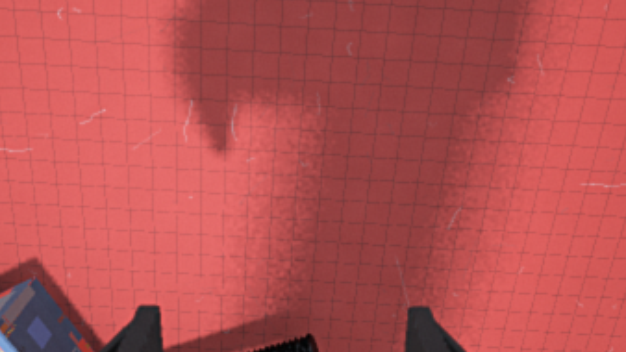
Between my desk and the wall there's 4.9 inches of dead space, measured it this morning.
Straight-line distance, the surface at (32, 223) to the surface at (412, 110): 7 inches.
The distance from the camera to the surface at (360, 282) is 10 inches.
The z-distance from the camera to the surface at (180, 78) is 8.4 inches.
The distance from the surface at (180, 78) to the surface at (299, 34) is 2.1 inches.
